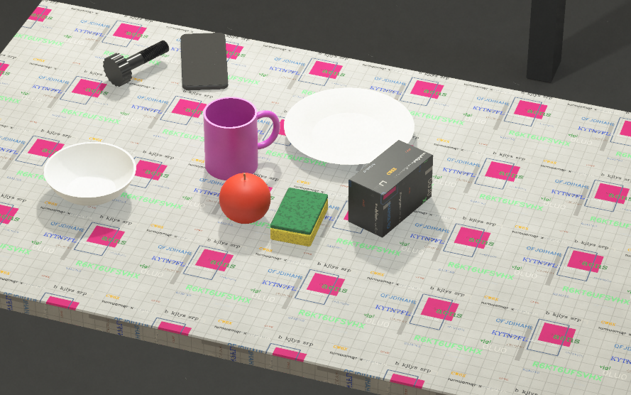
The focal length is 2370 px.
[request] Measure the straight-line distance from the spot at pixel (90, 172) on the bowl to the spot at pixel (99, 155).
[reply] around 0.03 m
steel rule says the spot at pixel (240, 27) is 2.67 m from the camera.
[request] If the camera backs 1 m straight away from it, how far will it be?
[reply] 3.67 m
